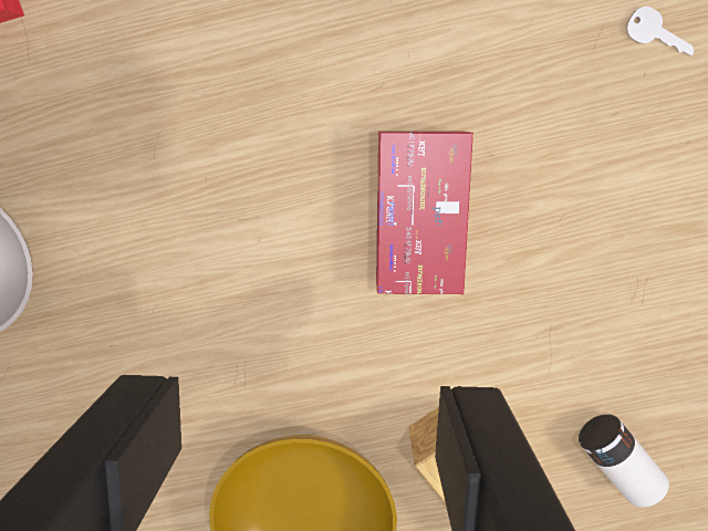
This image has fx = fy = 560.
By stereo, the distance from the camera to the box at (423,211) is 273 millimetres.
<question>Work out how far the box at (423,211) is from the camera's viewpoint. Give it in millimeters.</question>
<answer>273 millimetres</answer>
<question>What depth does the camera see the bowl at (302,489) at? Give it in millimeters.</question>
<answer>337 millimetres</answer>
